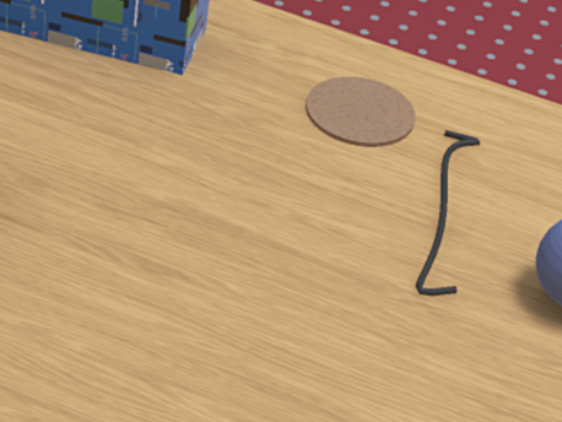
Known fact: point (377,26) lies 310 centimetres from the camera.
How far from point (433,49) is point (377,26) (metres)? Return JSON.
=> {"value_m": 0.128}
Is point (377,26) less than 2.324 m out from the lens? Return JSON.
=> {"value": false}
